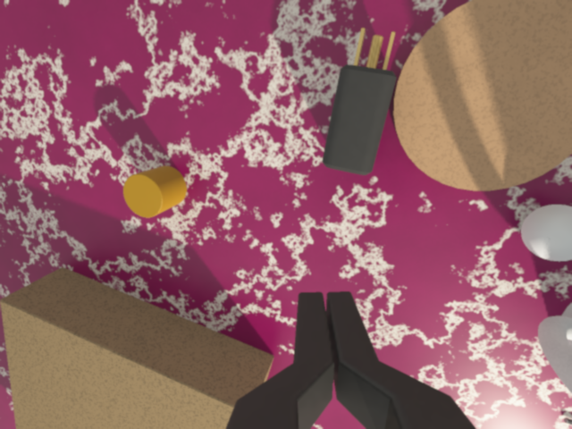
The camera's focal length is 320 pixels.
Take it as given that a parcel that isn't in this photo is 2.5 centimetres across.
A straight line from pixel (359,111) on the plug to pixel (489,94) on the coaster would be 6.6 centimetres long.
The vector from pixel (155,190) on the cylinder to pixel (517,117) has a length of 19.3 centimetres.
